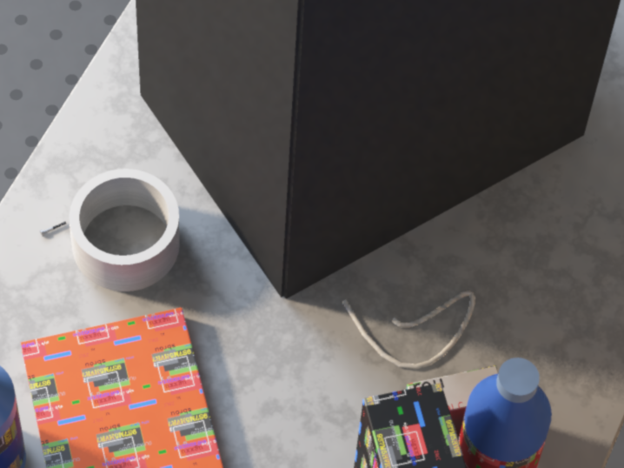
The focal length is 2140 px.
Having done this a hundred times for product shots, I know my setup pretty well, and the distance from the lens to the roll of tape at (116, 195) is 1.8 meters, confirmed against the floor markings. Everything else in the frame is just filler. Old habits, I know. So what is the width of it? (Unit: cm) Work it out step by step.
Distance from the camera: about 180.0 cm (as stated)
Edges: (70, 231), (178, 228)
Size in pixels = sqrt((178 - 70)^2 + (231 - 228)^2) = 108 px
Actual size = distance from the camera * size in pixels / focal length = 180.0 * 108 / 2140 = 9.1 cm
